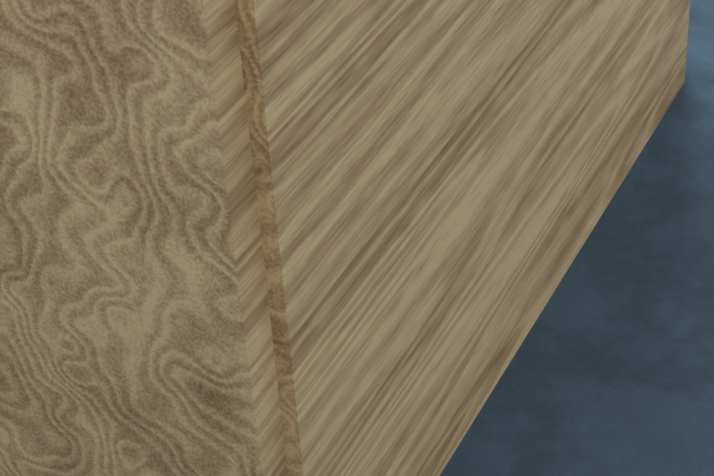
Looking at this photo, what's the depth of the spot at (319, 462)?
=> 31.9 cm
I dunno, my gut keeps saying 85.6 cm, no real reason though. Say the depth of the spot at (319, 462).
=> 31.9 cm
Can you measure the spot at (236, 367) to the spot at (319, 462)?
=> 3.8 cm
